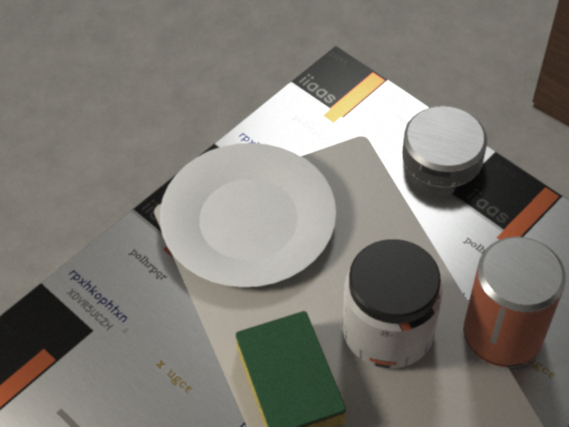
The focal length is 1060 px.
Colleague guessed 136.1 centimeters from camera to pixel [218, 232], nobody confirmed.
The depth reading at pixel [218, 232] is 103.7 centimeters.
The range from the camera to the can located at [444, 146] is 105.5 centimeters.
